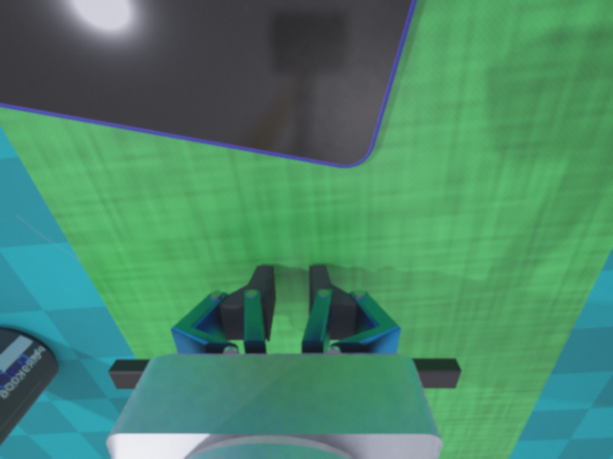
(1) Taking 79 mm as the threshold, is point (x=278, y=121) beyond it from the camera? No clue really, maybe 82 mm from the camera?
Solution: Yes
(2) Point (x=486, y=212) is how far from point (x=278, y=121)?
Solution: Around 102 mm
